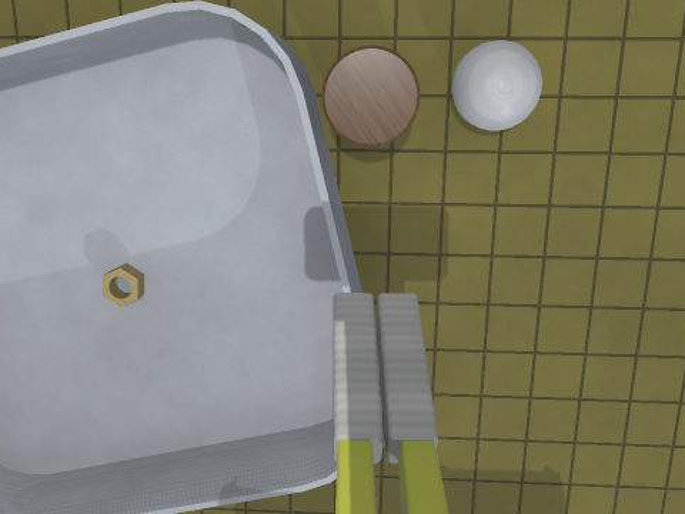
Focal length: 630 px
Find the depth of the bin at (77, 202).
About 0.332 m.

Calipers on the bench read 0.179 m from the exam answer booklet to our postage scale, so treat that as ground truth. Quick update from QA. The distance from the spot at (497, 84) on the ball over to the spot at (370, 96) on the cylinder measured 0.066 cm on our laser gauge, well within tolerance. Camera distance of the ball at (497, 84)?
I'd say 0.273 m.

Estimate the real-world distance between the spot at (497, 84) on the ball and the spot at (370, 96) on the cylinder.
Roughly 0.066 m. The 0.066 cm figure must have the wrong number or unit.

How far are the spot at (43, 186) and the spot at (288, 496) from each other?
About 0.227 m apart.

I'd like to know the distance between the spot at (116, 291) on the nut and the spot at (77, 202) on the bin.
Approximately 0.052 m.

